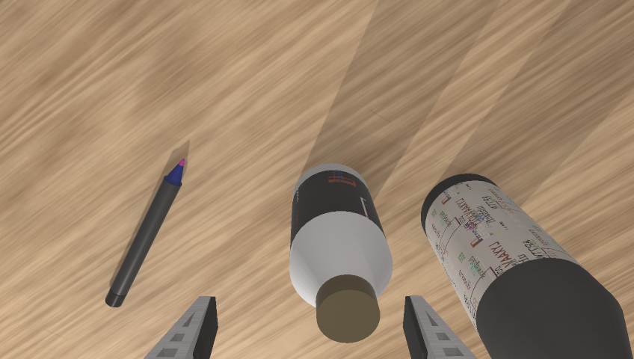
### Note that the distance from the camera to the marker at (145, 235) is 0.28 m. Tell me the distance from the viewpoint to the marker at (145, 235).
0.28 m

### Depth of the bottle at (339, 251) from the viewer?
roughly 0.196 m

